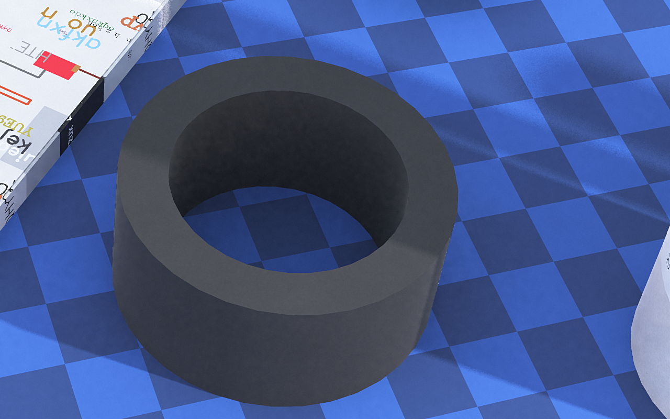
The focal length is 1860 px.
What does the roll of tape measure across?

Roughly 10.4 cm

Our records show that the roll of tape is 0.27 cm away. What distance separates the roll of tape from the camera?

I think there's been a mix-up: it looks like 62.9 cm, not 0.27 cm.

